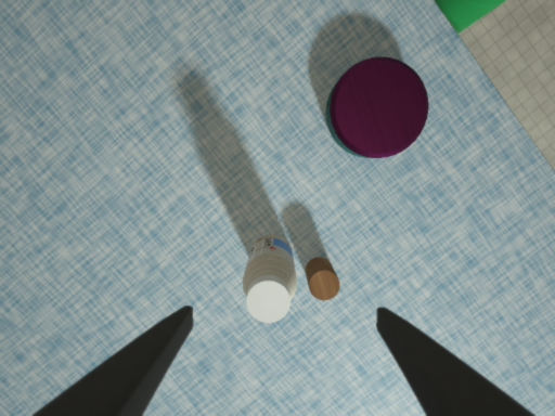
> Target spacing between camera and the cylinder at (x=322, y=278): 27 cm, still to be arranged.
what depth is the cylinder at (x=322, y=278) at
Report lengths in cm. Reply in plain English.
The cylinder at (x=322, y=278) sits 32 cm from the camera.
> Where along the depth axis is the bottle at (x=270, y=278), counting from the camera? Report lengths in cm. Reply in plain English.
Seen from the camera, the bottle at (x=270, y=278) lies at a depth of 24 cm.
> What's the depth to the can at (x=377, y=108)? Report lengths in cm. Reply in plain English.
The can at (x=377, y=108) has a depth from the camera of 30 cm.
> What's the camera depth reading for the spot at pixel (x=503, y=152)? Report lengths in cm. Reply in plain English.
Measured from the camera, the spot at pixel (x=503, y=152) is 34 cm away.
